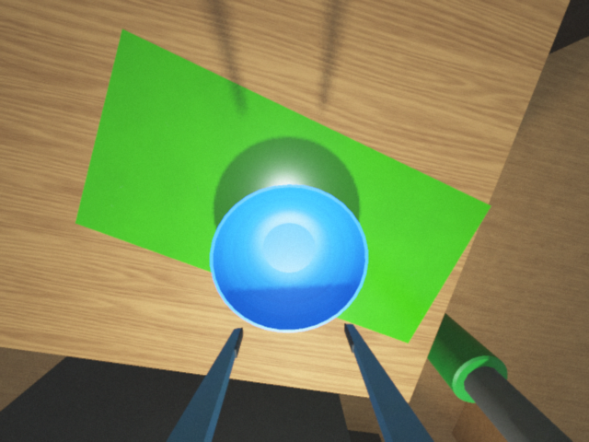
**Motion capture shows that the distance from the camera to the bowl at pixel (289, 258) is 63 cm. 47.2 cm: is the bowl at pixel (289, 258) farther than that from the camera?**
Yes

